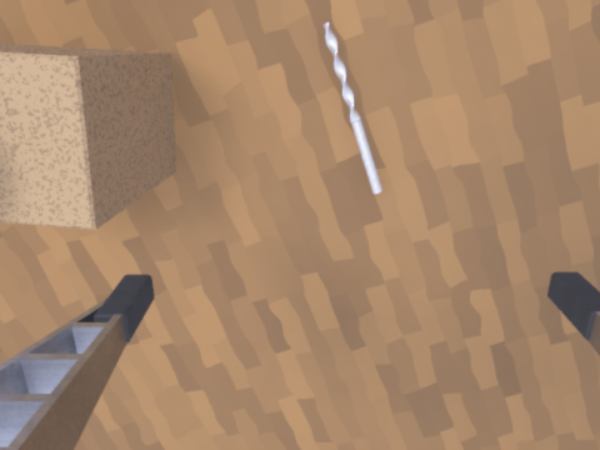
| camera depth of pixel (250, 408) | 9.3in |
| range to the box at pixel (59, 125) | 5in |
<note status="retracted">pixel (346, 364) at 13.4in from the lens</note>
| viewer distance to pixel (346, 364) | 8.7in |
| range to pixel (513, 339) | 8.3in |
